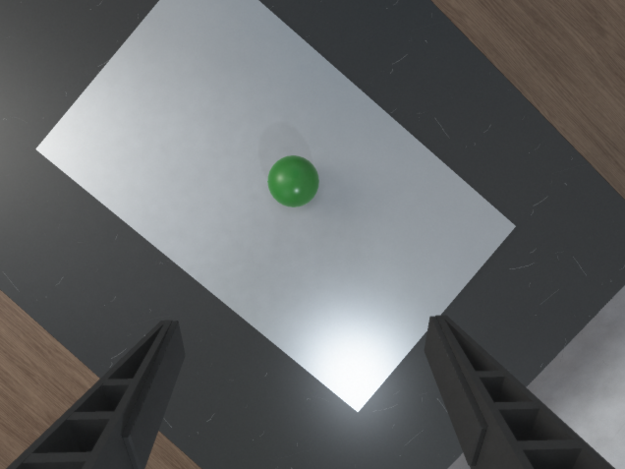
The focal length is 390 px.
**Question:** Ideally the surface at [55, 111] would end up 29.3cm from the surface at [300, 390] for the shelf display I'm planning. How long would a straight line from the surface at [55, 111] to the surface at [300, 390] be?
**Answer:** Straight line: 43.3cm.

